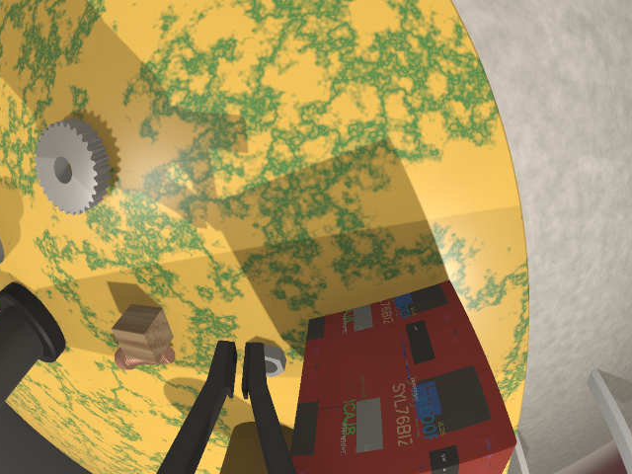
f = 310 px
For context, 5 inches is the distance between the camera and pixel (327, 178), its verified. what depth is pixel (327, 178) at 5 inches
